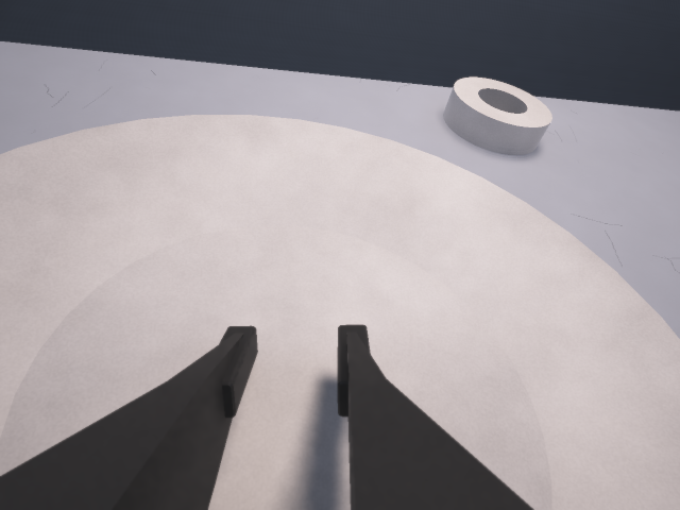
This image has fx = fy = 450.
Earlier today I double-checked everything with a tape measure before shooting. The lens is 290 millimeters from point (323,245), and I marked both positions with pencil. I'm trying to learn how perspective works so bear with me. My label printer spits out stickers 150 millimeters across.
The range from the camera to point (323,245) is 290 millimeters.
